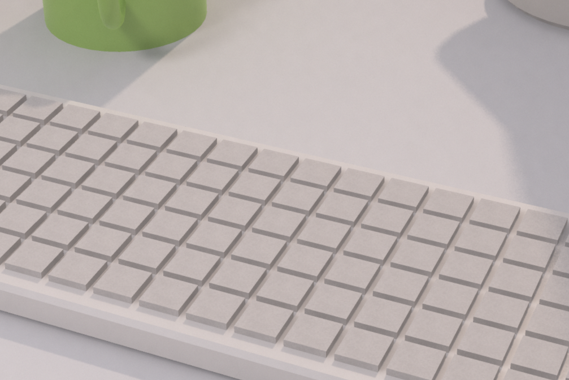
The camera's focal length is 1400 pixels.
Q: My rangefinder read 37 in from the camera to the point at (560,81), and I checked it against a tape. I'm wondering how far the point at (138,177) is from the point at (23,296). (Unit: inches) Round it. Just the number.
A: 5
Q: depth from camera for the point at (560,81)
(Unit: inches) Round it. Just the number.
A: 37
